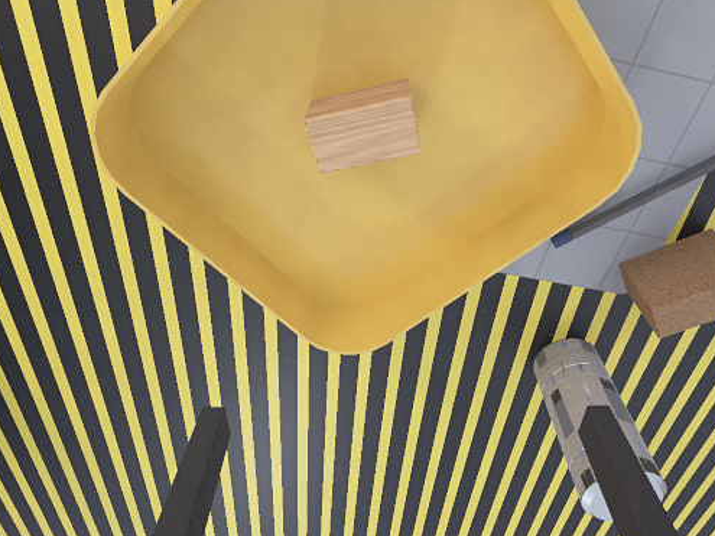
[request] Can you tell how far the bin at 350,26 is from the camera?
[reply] Roughly 11.9 inches.
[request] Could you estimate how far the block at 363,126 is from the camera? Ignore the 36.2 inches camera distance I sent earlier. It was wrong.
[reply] I'd say 11.4 inches.
